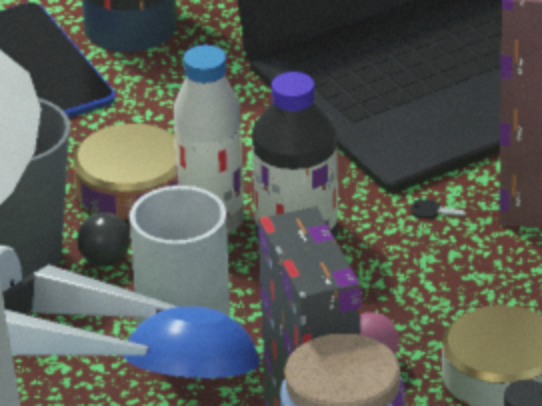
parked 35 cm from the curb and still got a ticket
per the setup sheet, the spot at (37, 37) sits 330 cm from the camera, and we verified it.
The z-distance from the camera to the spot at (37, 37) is 330 cm.
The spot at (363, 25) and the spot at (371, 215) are 28 cm apart.
